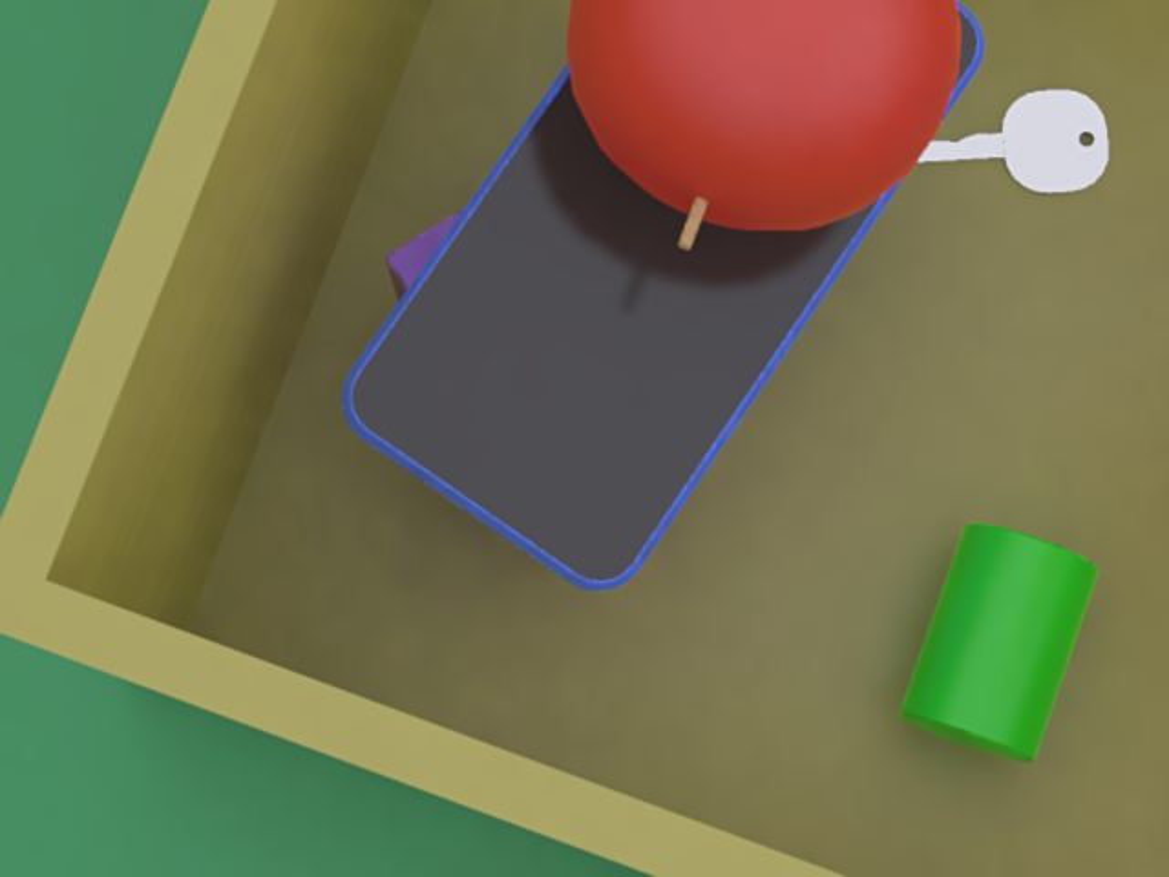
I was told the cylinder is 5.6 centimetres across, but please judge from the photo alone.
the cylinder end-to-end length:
5 centimetres
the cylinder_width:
3.2 centimetres
